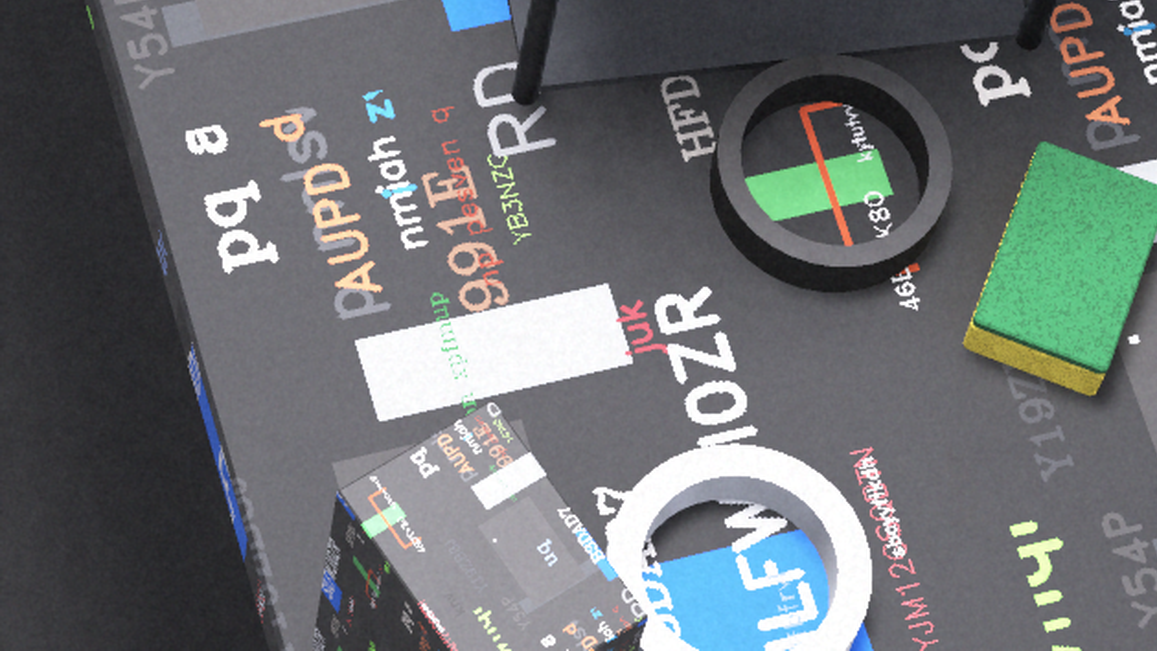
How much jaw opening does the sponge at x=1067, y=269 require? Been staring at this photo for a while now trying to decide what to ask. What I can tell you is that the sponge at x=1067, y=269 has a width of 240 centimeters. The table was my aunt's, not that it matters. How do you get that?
240 centimeters can't be right, so I'll go by the picture.
Depth ≈ 193.3 cm
Opposite edges: (1001, 244), (1134, 293)
Apparent span = √((1134 - 1001)² + (293 - 244)²) = 142 px
Focal length ≈ 4890 px
Real span = depth · apparent span / focal length = 193.3 · 142 / 4890 = 5.6 cm
